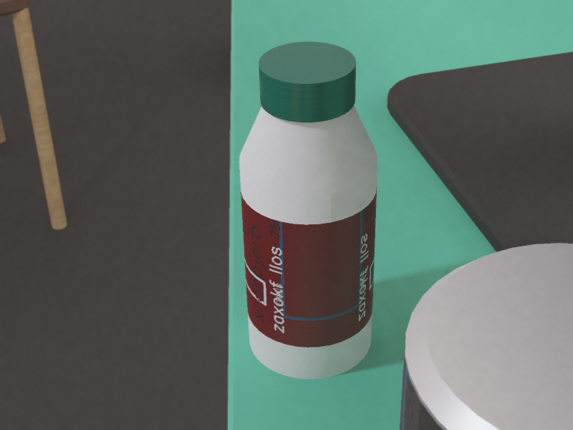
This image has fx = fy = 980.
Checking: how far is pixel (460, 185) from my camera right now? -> Roughly 16.9 inches.
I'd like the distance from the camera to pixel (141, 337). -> Roughly 61.8 inches.
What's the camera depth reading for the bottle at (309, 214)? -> Roughly 12 inches.
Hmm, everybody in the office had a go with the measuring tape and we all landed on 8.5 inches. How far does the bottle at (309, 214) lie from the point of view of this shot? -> 8.5 inches.
